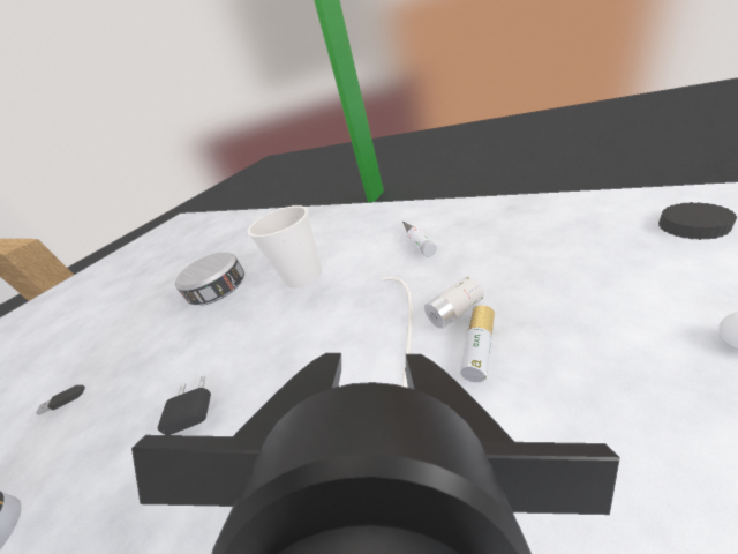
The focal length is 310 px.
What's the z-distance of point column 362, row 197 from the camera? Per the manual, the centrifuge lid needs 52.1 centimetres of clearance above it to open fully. 286.9 centimetres.
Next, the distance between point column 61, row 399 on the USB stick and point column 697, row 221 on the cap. 64.9 centimetres.
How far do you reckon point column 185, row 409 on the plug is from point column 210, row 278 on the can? 18.4 centimetres.
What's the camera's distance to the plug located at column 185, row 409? 25.4 centimetres.
